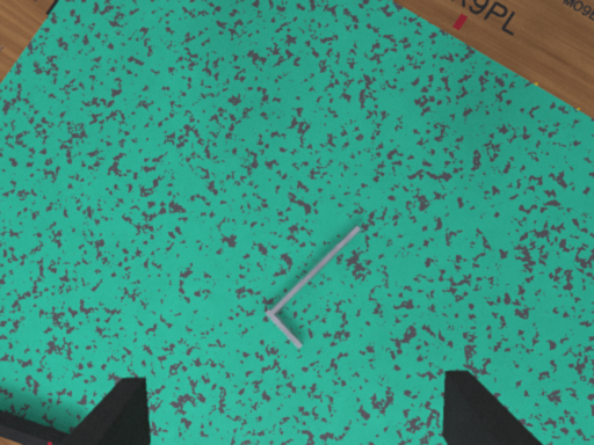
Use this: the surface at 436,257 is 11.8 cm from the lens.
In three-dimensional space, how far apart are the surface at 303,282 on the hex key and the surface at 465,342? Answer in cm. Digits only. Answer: 5.6
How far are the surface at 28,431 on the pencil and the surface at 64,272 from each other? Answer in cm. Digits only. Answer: 5.2
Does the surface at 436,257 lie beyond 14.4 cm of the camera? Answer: no
